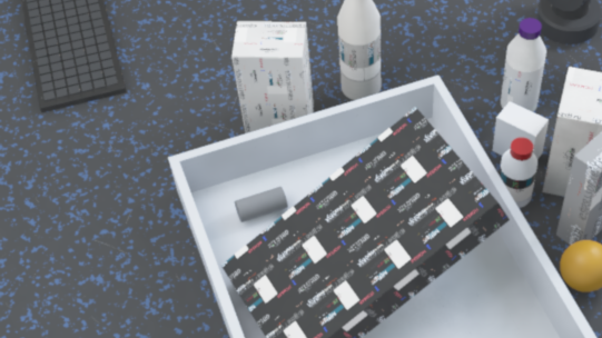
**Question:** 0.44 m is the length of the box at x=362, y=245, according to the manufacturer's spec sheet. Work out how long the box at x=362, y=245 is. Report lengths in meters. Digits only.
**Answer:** 0.44

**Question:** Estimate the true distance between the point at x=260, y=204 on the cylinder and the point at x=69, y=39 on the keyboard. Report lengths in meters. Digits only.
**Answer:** 0.65

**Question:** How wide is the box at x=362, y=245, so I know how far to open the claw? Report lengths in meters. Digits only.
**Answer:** 0.26

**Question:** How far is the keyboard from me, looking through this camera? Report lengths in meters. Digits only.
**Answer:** 2.22

